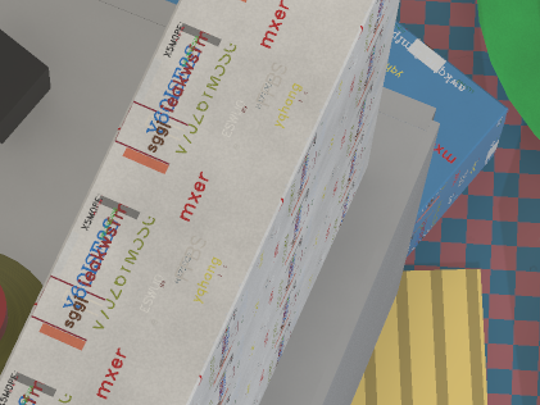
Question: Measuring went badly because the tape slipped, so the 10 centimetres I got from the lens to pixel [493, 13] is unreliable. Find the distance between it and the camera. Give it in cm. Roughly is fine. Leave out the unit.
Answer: 162

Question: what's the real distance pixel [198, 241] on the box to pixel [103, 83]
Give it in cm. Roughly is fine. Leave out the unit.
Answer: 31

